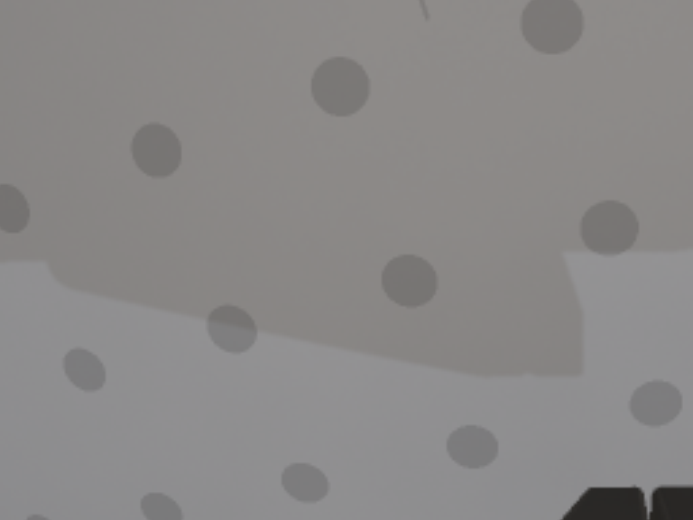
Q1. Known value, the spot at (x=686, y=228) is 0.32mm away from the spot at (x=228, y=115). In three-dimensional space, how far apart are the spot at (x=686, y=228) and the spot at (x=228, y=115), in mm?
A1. I think there's been a mix-up: it looks like 53mm, not 0.32mm.

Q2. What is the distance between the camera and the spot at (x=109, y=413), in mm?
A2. about 120mm

